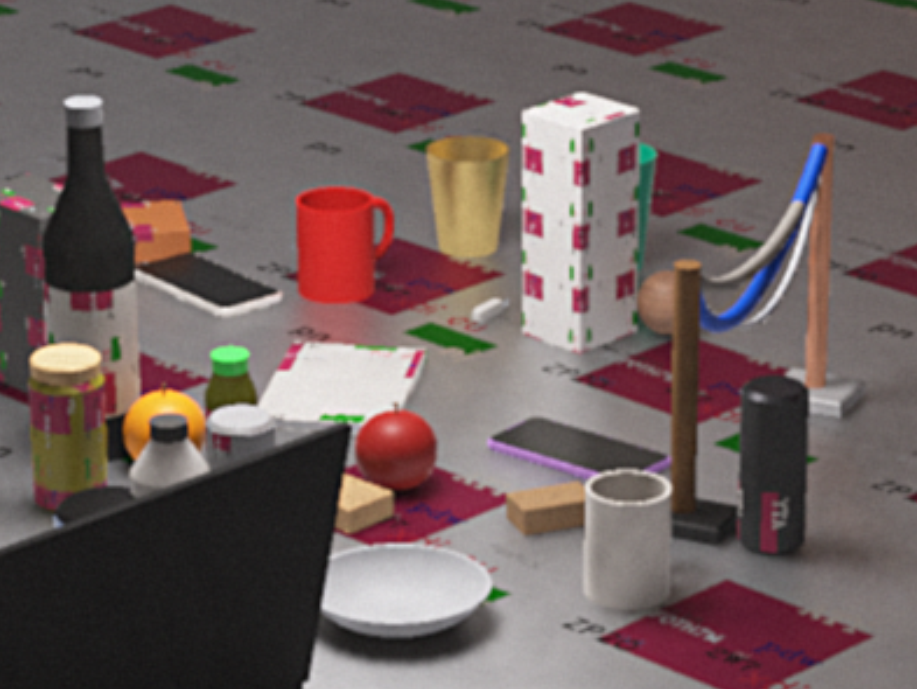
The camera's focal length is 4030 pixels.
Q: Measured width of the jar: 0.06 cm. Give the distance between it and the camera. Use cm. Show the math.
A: 0.06 cm can't be right, so I'll go by the picture.
Real size ≈ 5.9 cm
Edges: (30, 430), (104, 427)
Size in pixels = √((104 - 30)² + (430 - 427)²) = 74 px
Depth = focal length · real size / size in pixels = 4030 · 5.9 / 74 = 321.3 cm
